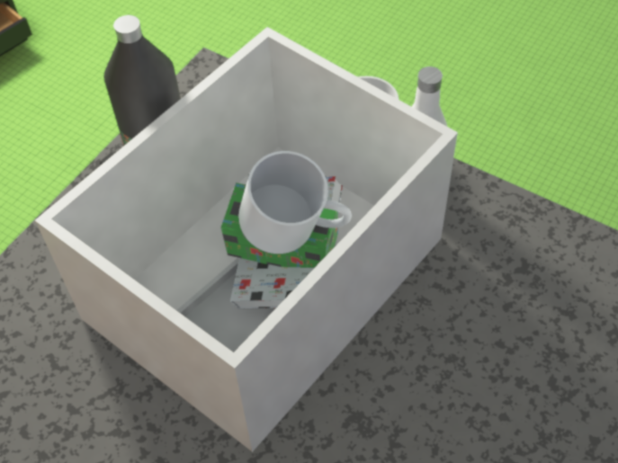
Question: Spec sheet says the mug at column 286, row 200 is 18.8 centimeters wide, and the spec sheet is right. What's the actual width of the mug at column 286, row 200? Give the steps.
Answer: Physical size = 18.8 cm (from the question)
No estimate is needed, so the answer is 18.8 cm.
